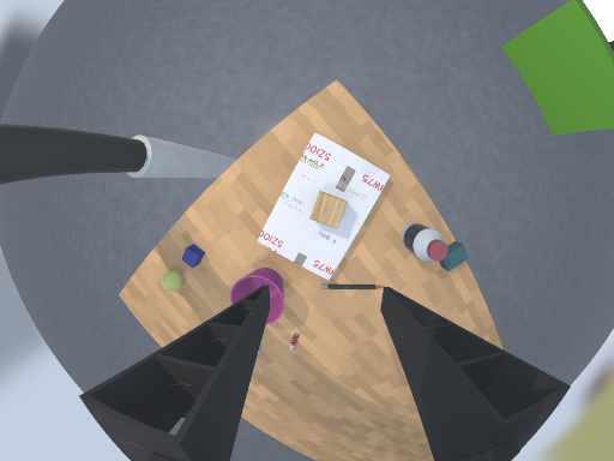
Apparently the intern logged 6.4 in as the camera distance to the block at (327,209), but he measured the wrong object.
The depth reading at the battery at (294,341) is 17.9 in.
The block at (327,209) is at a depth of 13.6 in.
